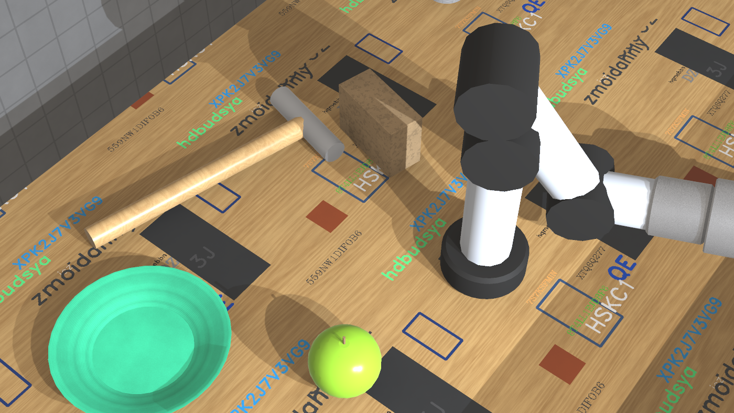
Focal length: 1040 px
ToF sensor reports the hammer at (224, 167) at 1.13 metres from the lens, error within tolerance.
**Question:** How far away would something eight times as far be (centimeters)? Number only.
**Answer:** 904

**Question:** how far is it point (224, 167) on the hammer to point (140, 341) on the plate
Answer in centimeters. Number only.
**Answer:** 21.9

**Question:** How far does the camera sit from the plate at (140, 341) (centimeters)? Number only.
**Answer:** 101.4

